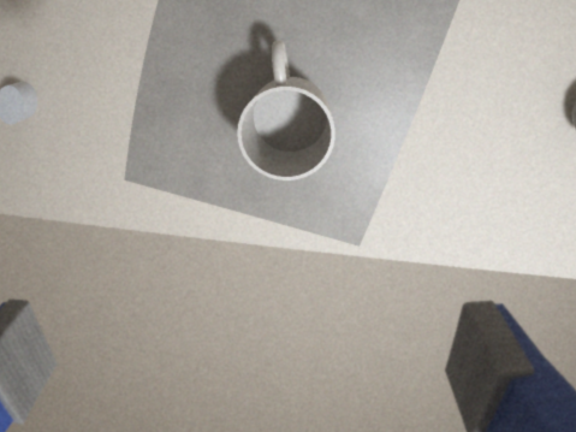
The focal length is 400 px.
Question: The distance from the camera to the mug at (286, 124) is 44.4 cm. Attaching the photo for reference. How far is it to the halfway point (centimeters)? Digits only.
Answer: 22.2

